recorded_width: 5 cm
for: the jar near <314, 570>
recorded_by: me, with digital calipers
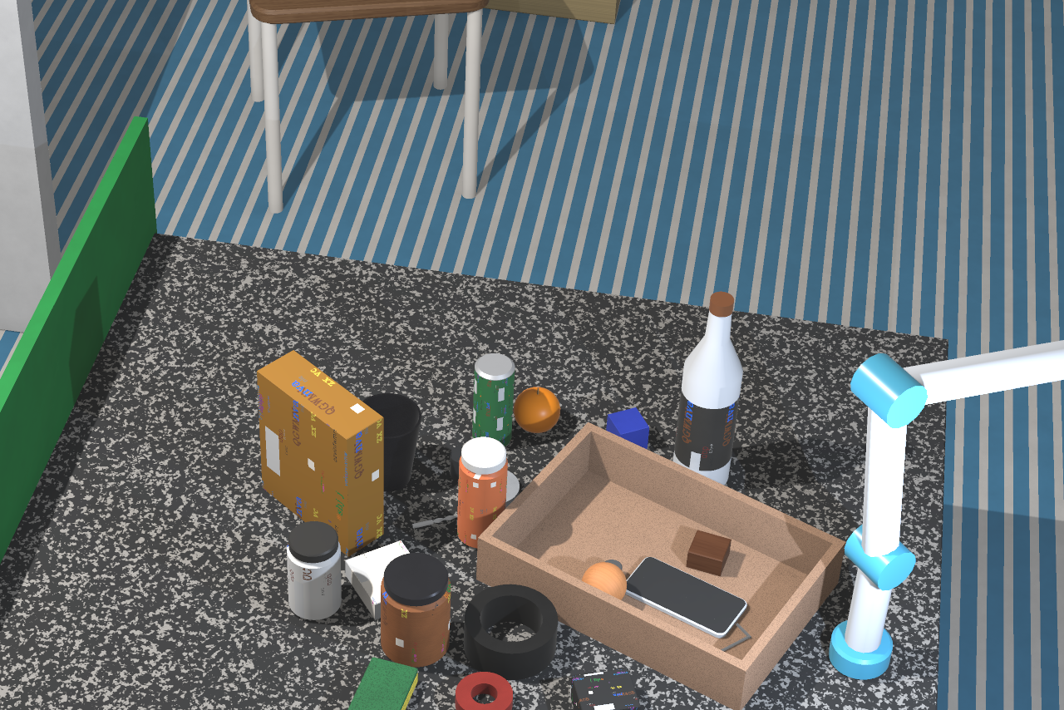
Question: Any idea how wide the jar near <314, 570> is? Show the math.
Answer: Actual size ≈ 5.0 cm (your figure)
There's nothing to calculate: the width is 5.0 cm.
